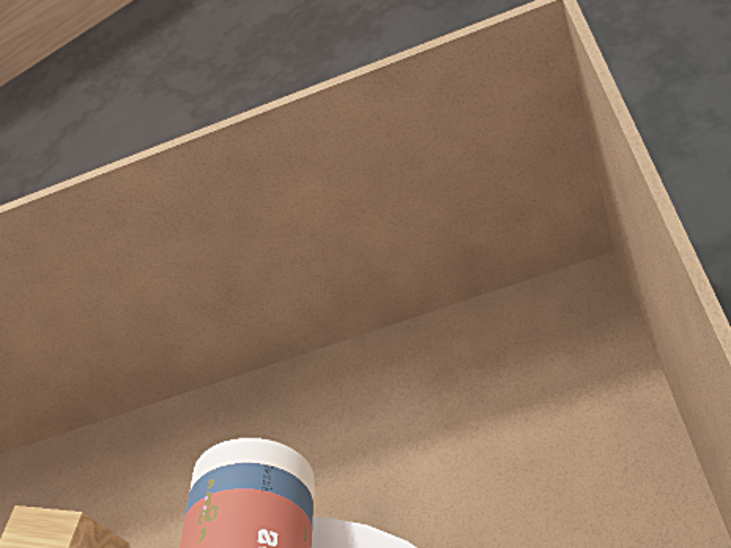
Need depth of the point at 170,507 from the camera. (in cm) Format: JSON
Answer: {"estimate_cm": 49.8}
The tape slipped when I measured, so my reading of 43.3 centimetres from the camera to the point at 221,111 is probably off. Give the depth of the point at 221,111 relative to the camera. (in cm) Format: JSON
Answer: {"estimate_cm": 70}
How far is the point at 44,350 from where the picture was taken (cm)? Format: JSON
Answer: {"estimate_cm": 49.7}
